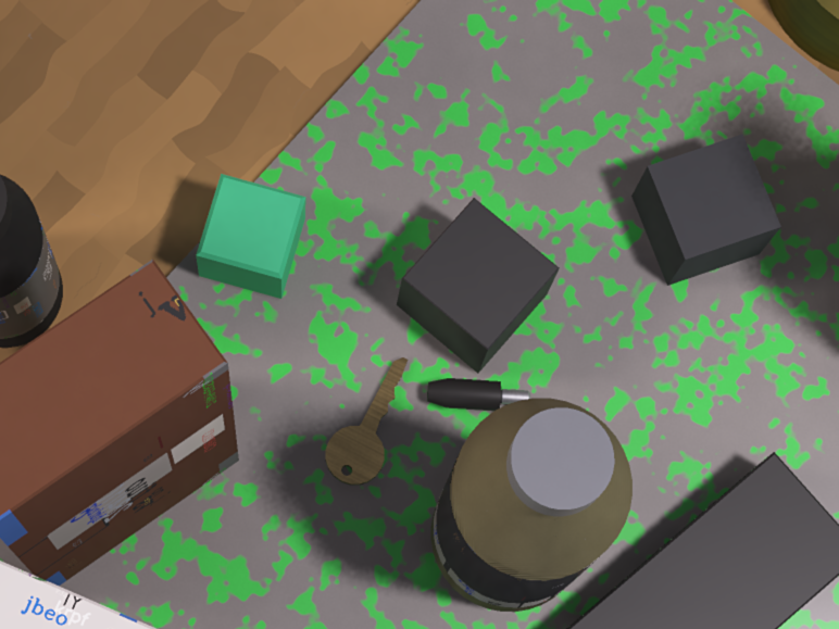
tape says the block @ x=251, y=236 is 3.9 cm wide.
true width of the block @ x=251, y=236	3.9 cm.
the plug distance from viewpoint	91.5 cm.
